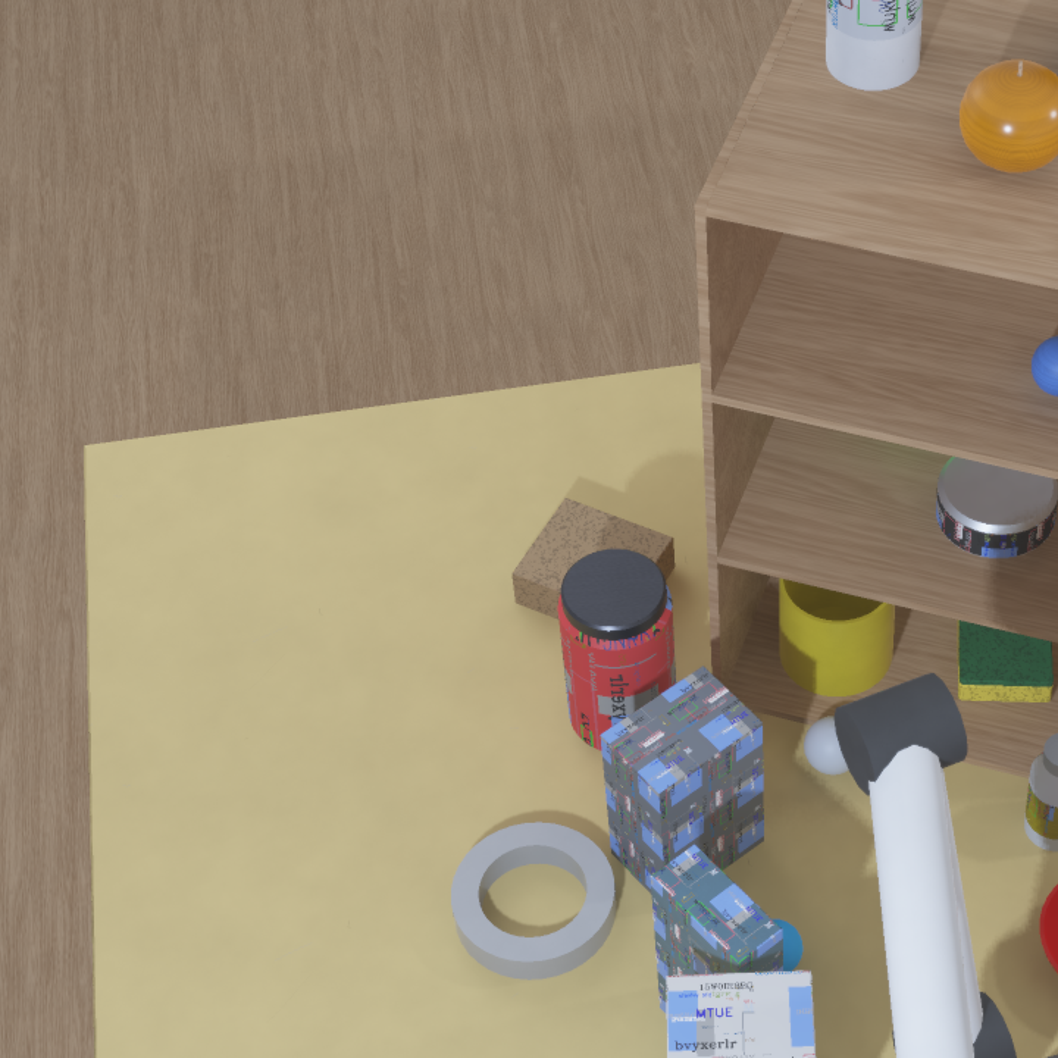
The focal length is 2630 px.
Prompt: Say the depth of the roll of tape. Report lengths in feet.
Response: 5.9

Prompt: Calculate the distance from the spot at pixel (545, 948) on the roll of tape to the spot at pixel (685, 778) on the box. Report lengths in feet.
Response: 0.5

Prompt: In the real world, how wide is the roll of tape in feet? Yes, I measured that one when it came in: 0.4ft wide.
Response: 0.4

